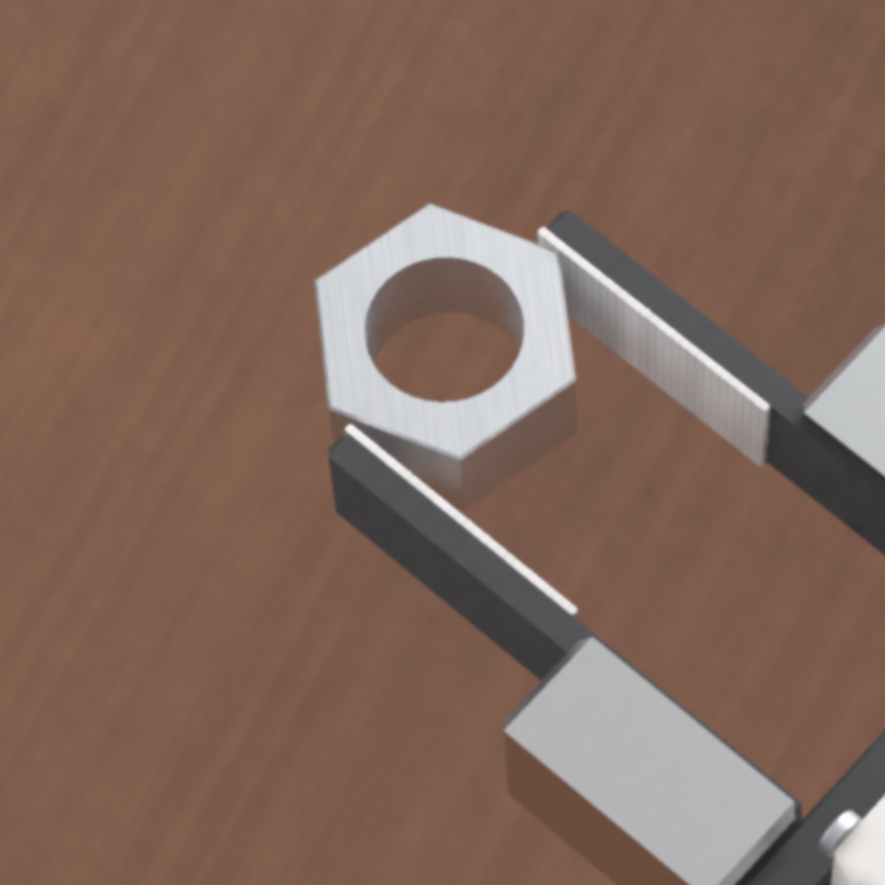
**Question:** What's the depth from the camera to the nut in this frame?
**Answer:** Around 55 cm.

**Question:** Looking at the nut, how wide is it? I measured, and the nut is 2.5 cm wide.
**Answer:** 2.5 cm.

